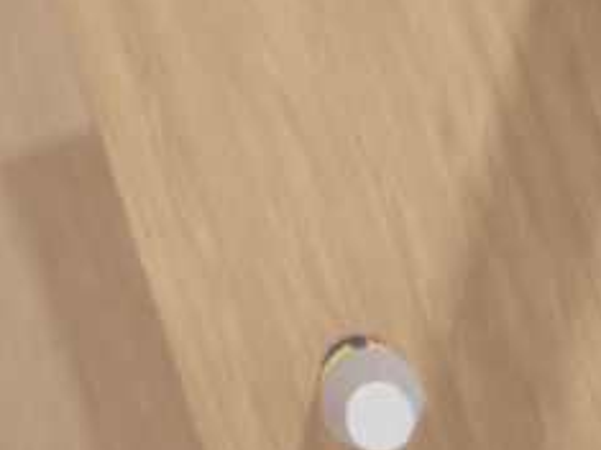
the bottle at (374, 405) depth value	31.4 cm
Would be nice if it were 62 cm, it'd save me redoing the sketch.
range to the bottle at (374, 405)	31.4 cm
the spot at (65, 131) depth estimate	114 cm
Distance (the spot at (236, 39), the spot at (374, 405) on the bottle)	28.7 cm
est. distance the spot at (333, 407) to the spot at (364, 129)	21.3 cm
